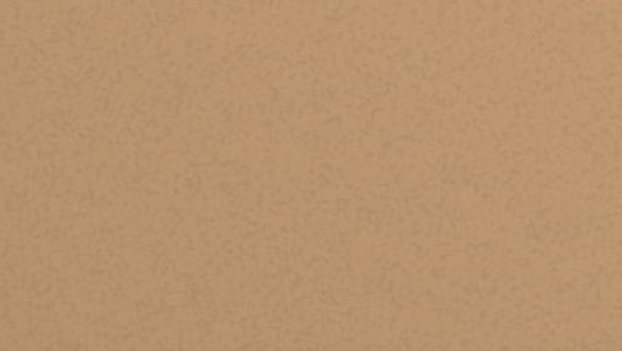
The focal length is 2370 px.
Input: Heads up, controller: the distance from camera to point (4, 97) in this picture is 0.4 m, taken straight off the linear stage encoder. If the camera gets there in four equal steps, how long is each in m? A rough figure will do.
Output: 0.1 m
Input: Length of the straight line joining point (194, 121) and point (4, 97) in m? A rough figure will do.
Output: ~0.03 m
